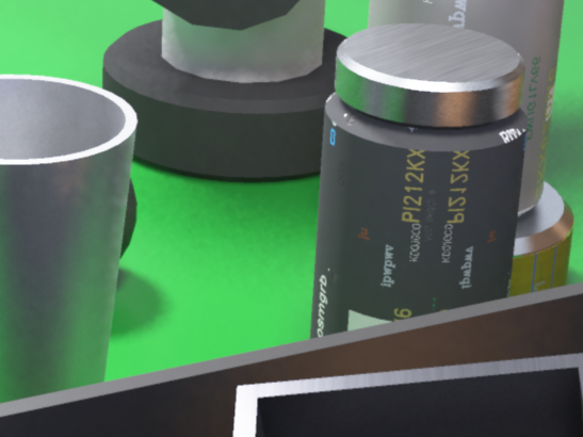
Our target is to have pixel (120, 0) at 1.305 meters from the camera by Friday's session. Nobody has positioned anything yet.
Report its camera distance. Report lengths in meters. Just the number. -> 1.031
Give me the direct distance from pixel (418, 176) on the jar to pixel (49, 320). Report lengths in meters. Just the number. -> 0.121
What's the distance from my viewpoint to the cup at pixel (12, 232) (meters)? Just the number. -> 0.56
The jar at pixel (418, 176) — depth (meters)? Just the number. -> 0.622
